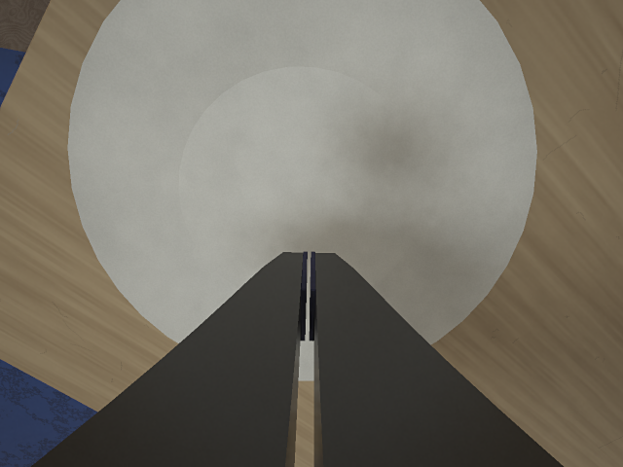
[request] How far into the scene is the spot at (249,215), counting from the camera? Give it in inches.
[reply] Approx. 7.3 in.
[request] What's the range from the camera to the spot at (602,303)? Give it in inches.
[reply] Approx. 8.1 in.
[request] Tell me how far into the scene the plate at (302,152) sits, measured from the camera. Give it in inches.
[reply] Approx. 6.7 in.
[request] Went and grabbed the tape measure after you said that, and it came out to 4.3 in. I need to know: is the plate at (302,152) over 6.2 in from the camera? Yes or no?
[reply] No.
